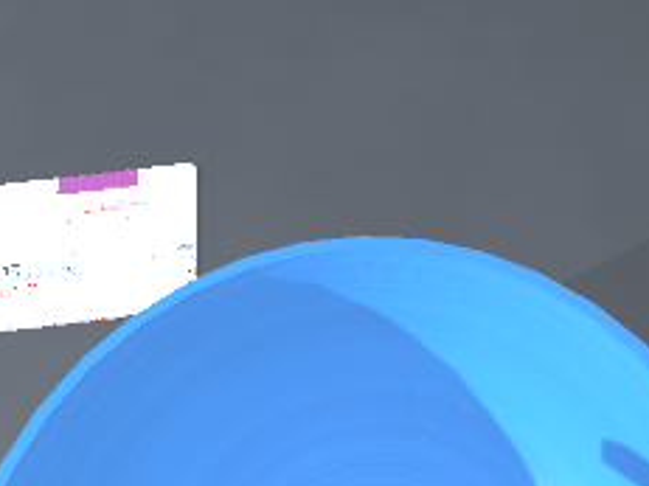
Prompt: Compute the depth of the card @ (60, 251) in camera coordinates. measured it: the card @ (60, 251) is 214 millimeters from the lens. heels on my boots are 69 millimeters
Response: 214 millimeters.

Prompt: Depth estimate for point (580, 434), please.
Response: 148 millimeters.

